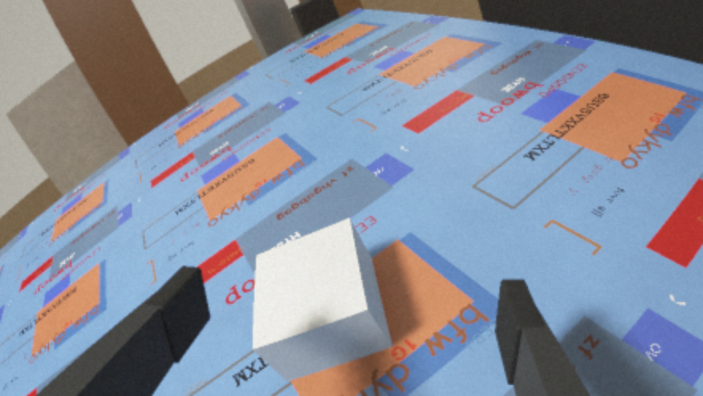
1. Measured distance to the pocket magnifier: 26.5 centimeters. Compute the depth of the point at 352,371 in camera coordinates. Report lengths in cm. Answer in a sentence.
It's about 17.4 centimeters away.
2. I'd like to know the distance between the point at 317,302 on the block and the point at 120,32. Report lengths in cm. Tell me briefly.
Just about 255.4 centimeters.
